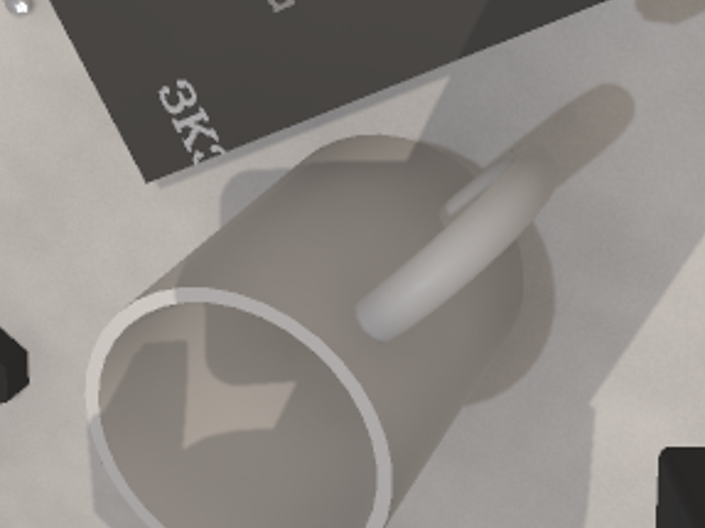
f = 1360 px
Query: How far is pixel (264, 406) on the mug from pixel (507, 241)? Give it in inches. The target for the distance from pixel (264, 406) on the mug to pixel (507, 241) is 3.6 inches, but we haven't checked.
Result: 3.7 inches
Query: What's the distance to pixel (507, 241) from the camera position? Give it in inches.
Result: 9.4 inches
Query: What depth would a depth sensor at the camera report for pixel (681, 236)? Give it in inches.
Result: 11.5 inches
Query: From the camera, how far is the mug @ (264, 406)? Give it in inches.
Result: 12.3 inches
